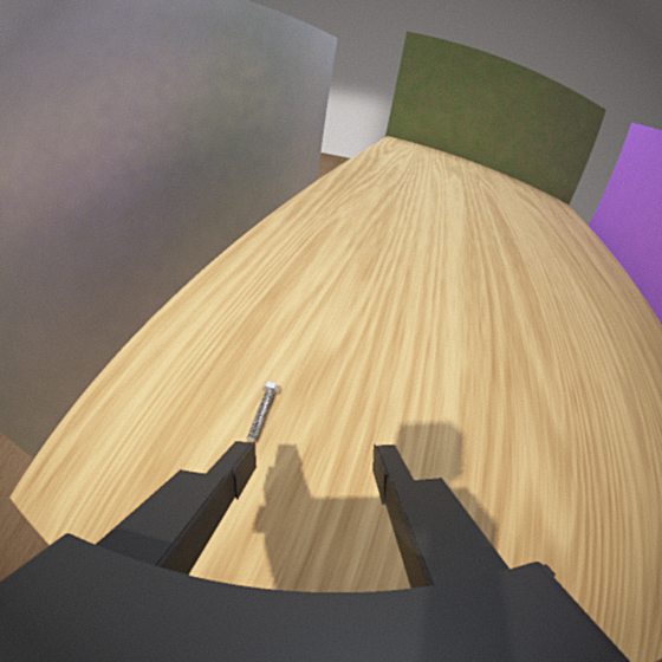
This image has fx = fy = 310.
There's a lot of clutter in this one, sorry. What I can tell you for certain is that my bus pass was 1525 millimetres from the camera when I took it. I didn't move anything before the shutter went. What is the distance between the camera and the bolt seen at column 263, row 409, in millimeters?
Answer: 240 millimetres
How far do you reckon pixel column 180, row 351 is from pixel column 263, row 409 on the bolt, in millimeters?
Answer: 108 millimetres
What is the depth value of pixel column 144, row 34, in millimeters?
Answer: 333 millimetres
